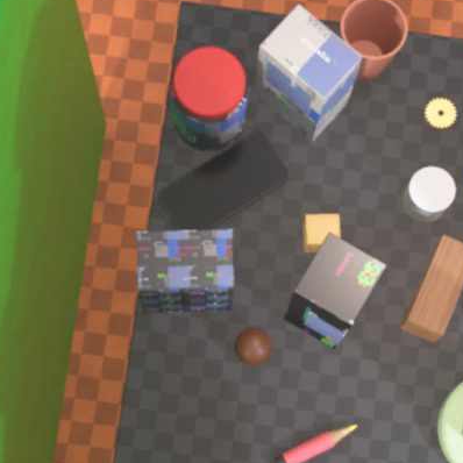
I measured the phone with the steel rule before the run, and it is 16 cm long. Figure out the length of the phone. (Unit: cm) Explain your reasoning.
Physical size = 16.0 cm (your figure)
There's nothing to calculate: the length is 16.0 cm.
